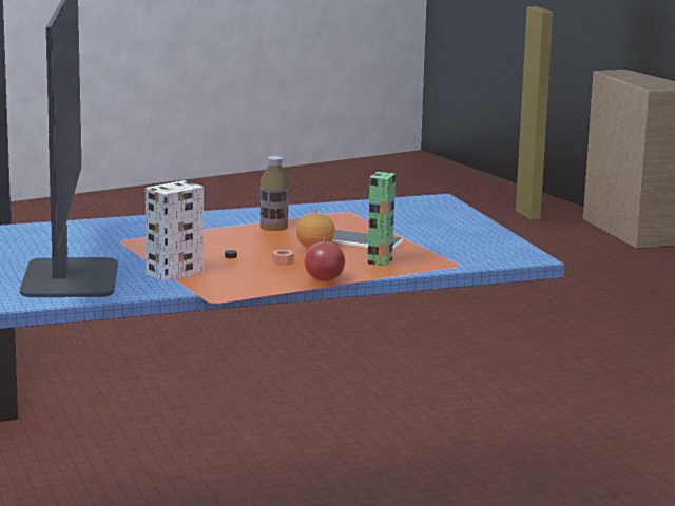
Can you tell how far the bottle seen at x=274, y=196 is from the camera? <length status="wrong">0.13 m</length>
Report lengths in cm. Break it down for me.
Real span ≈ 15.4 cm
Edges: (274, 156), (274, 230)
Apparent span = 230 - 156 = 74 px
Focal length ≈ 1640 px
Distance from the camera = focal length · real span / apparent span = 1640 · 15.4 / 74 = 341.3 cm
